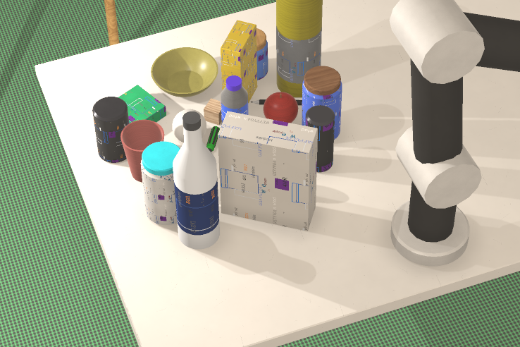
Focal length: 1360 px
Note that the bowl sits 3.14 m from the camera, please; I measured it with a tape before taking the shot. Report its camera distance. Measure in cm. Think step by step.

Distance = 314.0 cm, as given
No estimate is needed, so the answer is 314.0 cm.
